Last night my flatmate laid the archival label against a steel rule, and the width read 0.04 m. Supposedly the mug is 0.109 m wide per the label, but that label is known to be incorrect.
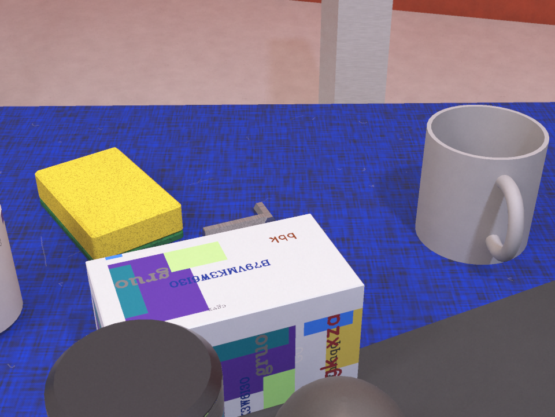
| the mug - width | 0.079 m |
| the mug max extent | 0.117 m |
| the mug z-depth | 0.516 m |
